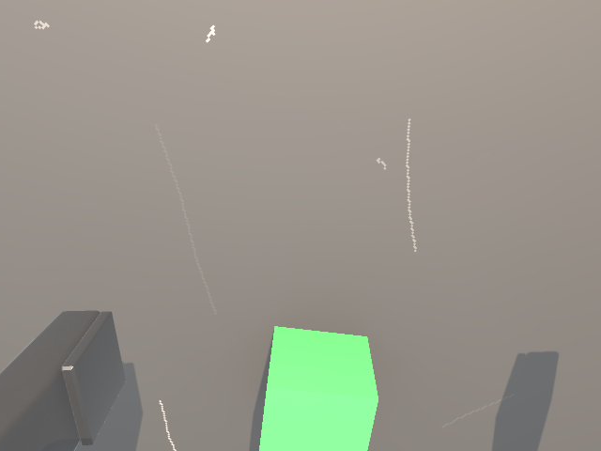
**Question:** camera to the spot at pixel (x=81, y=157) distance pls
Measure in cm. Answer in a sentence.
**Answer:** I'd estimate 12.9 centimetres.

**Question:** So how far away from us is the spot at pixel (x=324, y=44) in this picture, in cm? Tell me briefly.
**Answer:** Somewhere near 11.8 centimetres.

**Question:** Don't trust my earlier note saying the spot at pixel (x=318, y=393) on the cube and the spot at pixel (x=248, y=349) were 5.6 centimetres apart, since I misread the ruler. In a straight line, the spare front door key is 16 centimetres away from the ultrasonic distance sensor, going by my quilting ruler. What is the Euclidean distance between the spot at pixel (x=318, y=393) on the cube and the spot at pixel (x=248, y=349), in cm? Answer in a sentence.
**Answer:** It's about 3.4 centimetres.

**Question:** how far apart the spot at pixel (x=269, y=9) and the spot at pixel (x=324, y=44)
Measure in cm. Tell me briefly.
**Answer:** ~1.5 centimetres

